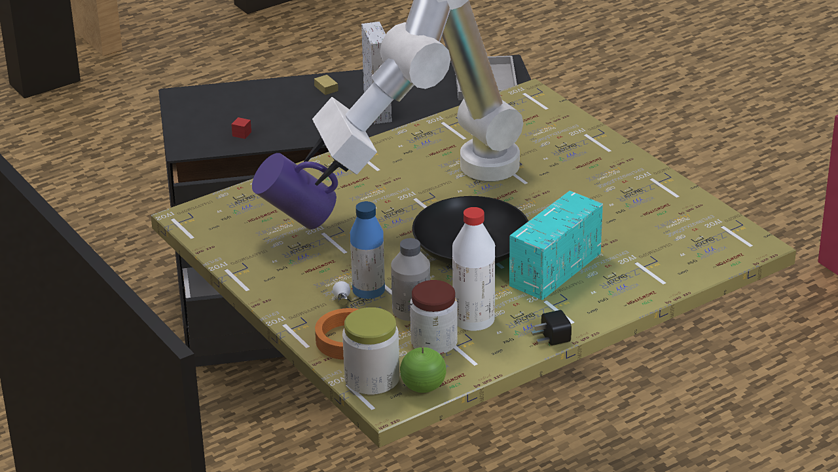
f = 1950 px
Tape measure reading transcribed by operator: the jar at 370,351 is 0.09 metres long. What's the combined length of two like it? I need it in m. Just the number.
0.18
